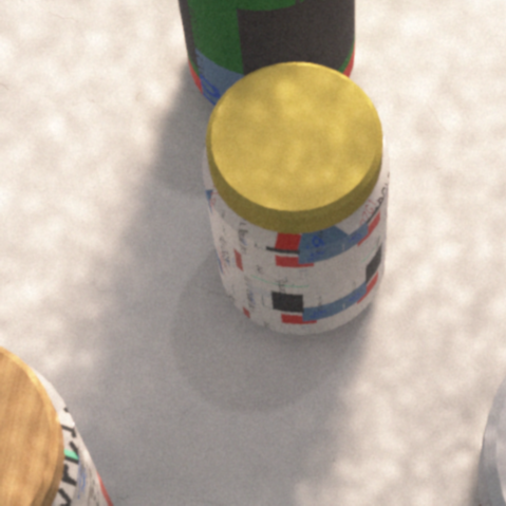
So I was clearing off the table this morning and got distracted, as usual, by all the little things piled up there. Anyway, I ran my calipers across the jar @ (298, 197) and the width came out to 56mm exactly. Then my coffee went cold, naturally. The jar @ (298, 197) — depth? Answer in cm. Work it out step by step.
Physical size = 5.6 cm (given)
Edges: (206, 198), (388, 198)
Apparent size = 388 - 206 = 182 px
Focal length ≈ 1620 px
Depth = focal length × physical size / apparent size = 1620 × 5.6 / 182 = 49.8 cm
